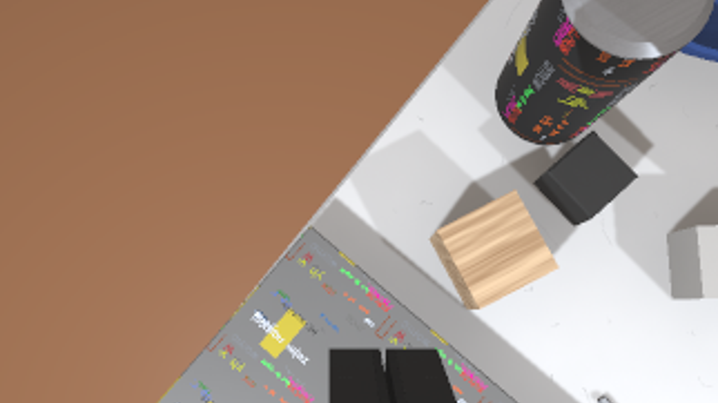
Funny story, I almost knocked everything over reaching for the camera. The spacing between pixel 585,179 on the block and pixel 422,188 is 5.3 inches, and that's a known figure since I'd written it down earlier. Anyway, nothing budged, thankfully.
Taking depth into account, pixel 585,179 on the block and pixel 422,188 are 5.3 inches apart.
